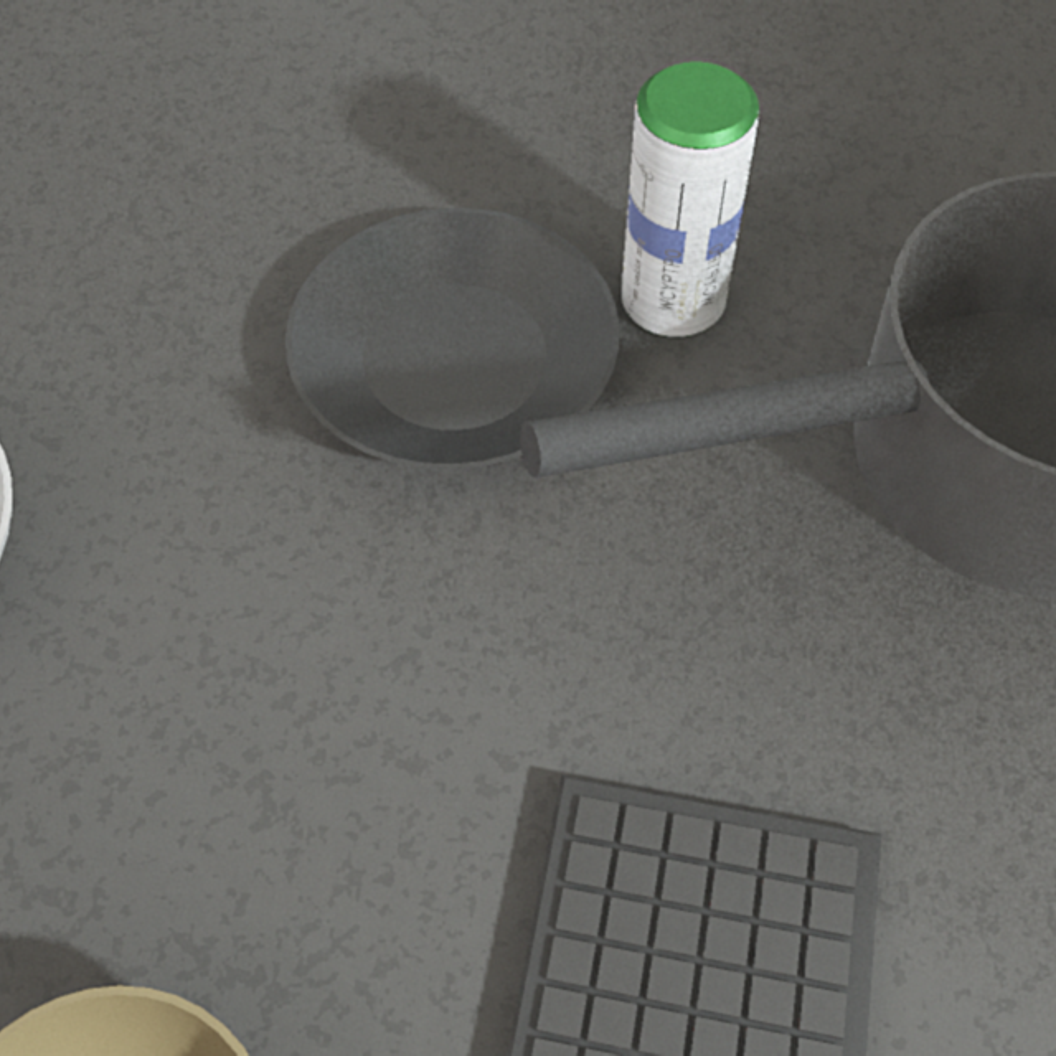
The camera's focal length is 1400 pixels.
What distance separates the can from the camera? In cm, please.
around 61.8 centimeters
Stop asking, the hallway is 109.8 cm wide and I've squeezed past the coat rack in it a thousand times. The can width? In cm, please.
around 5.1 centimeters
